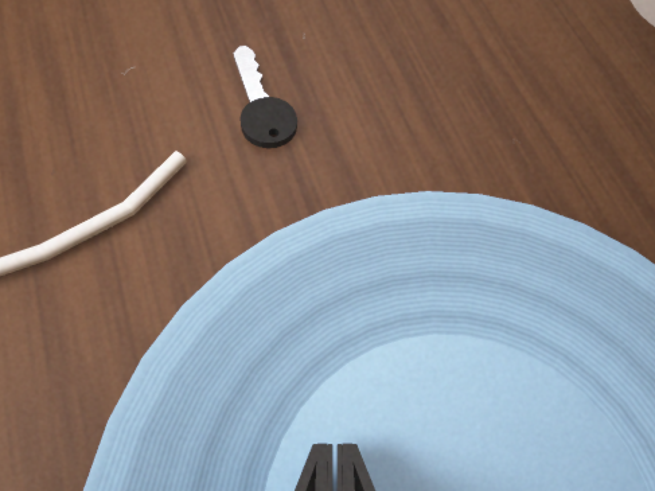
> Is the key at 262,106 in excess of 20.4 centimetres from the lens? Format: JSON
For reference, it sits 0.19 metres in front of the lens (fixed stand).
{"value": false}
